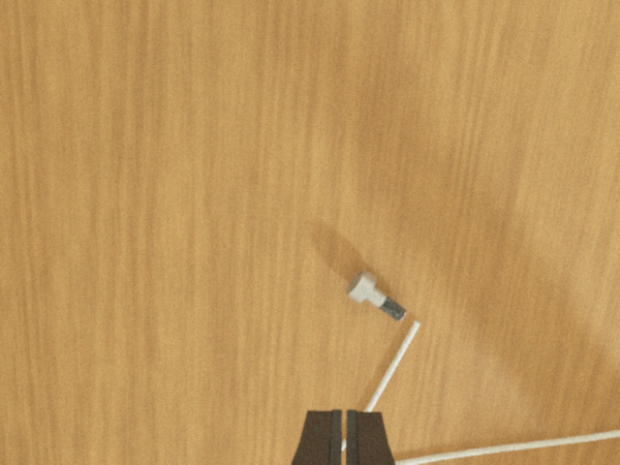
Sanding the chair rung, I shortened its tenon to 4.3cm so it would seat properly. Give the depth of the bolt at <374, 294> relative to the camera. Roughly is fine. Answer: About 23cm.
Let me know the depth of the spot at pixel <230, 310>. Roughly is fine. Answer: About 25cm.
